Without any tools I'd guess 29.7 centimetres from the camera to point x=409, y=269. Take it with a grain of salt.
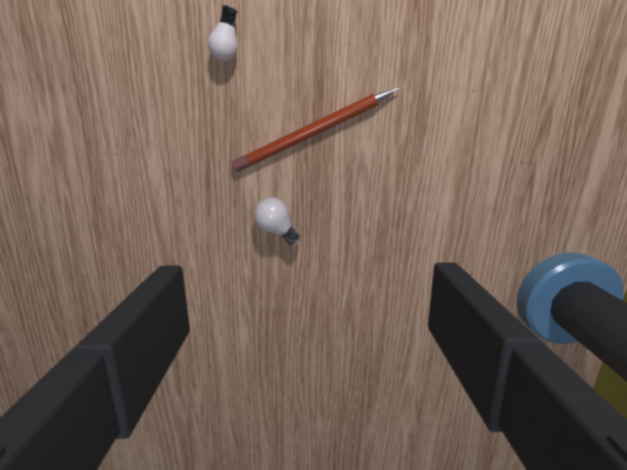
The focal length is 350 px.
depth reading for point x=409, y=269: 33.8 centimetres.
